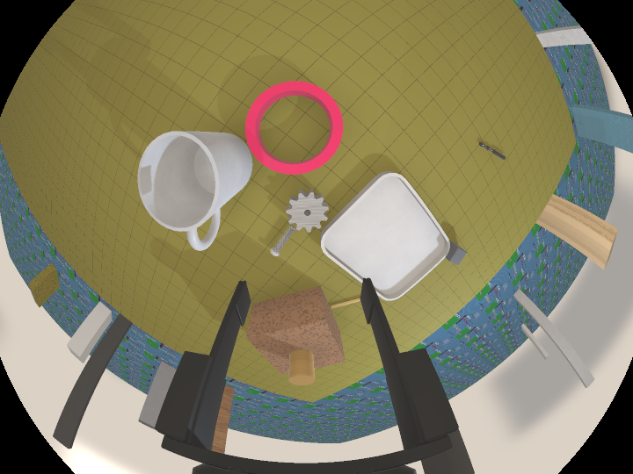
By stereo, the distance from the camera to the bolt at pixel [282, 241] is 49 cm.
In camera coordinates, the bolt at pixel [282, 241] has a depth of 49 cm.
